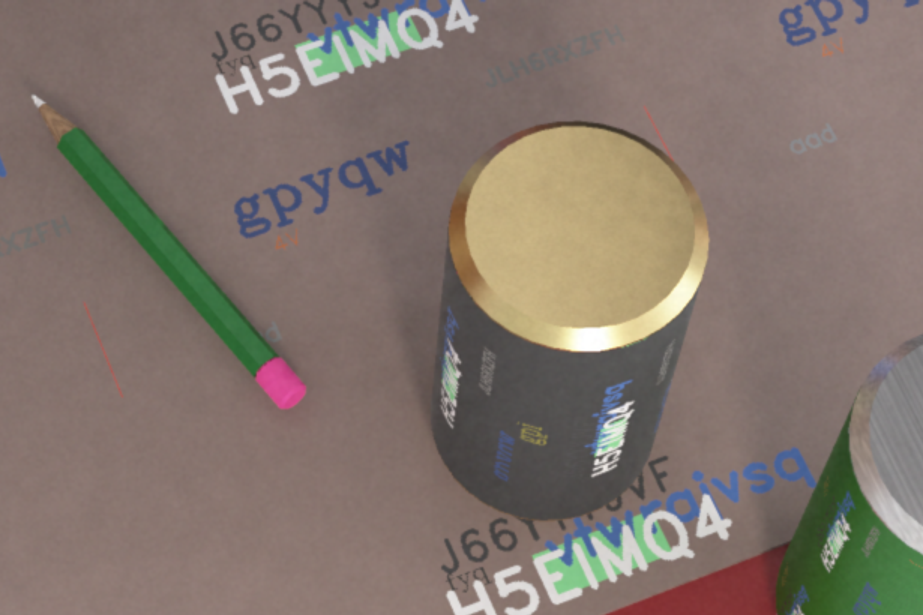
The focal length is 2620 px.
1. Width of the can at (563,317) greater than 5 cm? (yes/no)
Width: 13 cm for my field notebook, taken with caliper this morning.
yes
